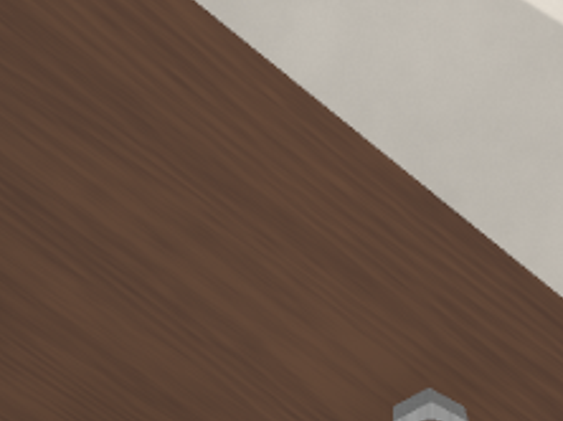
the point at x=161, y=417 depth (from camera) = 274 mm
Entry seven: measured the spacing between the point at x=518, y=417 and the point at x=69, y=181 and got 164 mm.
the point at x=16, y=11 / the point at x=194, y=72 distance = 53 mm
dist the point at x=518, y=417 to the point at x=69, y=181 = 164 mm
